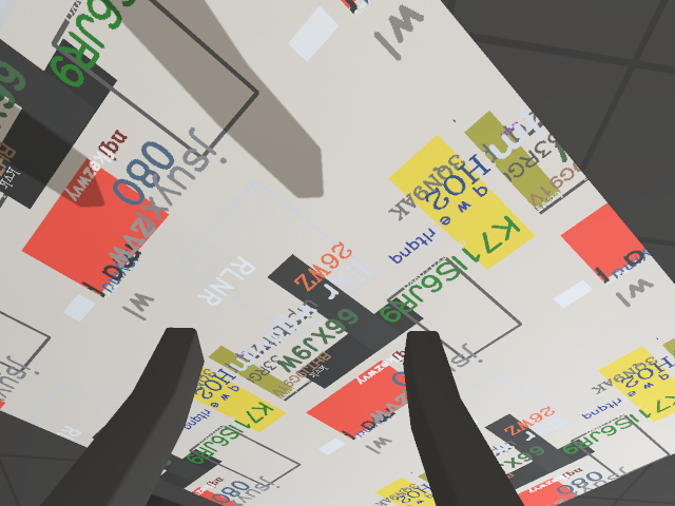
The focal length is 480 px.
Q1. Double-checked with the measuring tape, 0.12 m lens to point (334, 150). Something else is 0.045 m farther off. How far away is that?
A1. It works out to 0.165 m.

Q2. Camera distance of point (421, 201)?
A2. The depth is 0.129 m.

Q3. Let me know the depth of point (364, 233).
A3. The camera is 0.134 m from point (364, 233).

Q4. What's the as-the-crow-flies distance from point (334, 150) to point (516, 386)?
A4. 0.111 m

